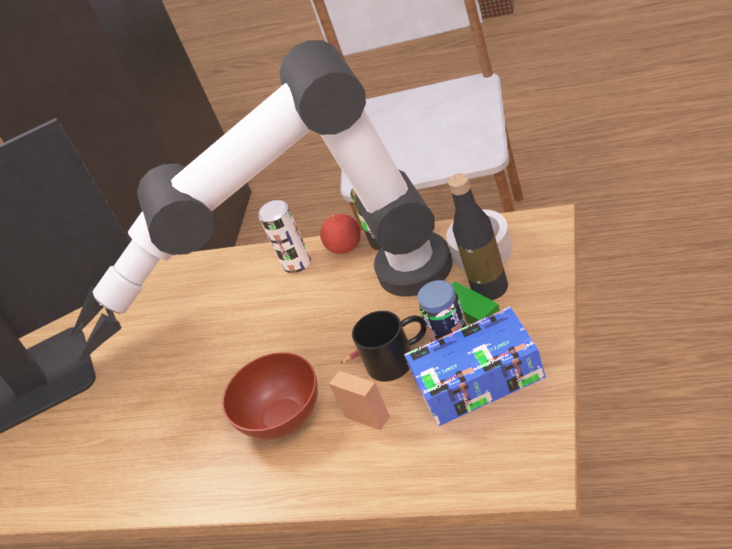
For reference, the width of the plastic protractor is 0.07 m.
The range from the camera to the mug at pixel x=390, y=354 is 1.62 m.
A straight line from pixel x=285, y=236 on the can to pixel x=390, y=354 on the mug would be 0.33 m long.
